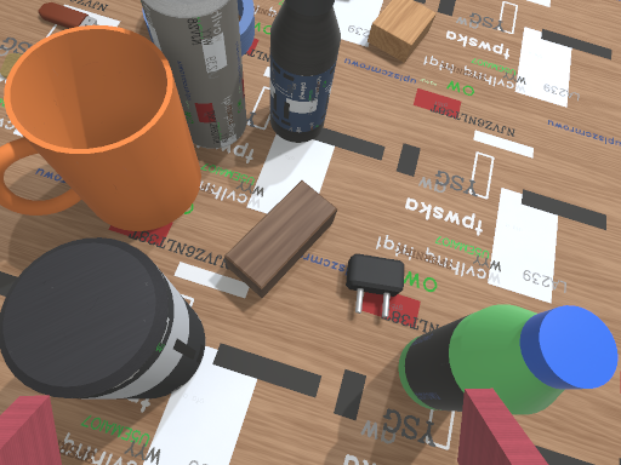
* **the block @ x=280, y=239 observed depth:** 28.8 cm
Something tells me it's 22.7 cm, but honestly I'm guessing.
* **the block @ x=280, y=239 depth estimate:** 28.8 cm
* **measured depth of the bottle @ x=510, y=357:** 17.5 cm
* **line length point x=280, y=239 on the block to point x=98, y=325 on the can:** 13.9 cm
